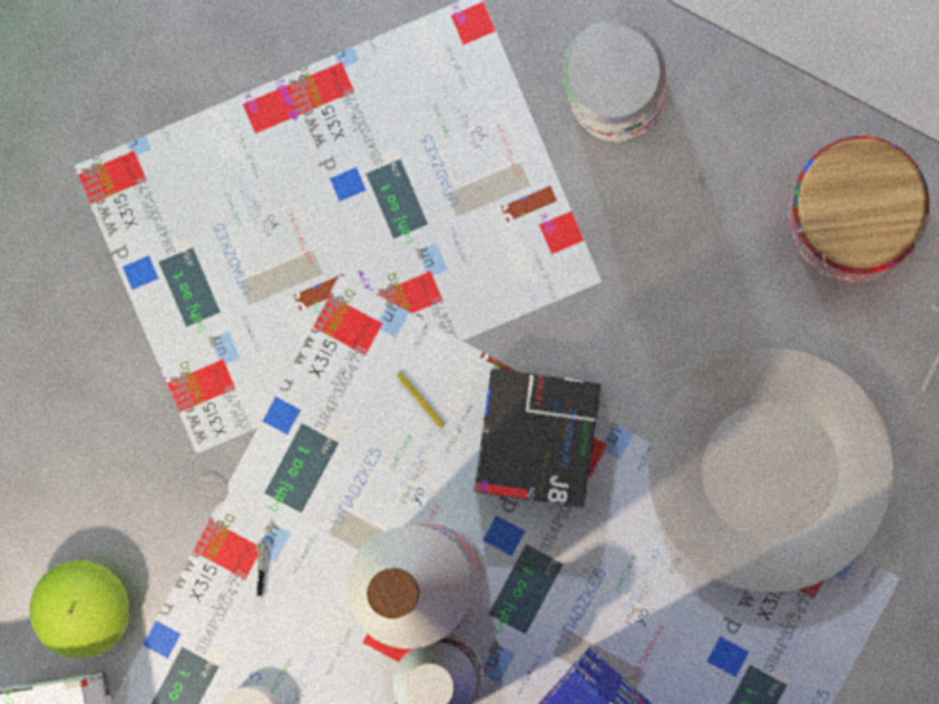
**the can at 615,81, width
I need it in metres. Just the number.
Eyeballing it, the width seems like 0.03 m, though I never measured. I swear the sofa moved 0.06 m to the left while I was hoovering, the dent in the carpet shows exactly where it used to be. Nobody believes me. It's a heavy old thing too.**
0.06

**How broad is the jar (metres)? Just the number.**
0.09

